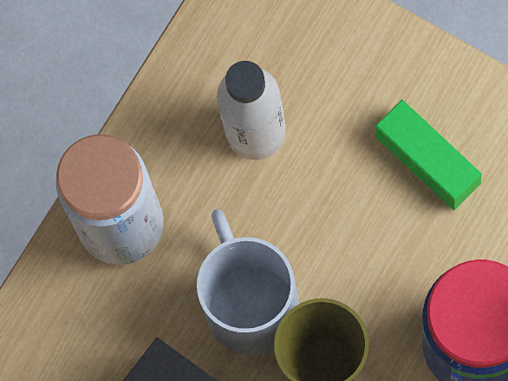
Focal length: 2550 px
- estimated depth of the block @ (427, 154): 2.05 metres
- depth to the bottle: 1.97 metres
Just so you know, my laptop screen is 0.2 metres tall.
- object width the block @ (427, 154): 0.04 metres
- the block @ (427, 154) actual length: 0.09 metres
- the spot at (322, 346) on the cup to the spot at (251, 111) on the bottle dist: 0.2 metres
